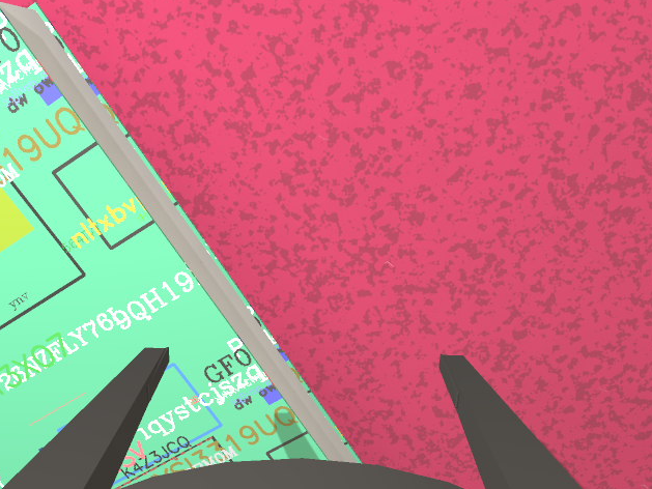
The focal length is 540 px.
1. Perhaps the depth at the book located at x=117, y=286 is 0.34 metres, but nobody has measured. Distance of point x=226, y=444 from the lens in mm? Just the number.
201
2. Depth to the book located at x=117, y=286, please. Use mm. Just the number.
183
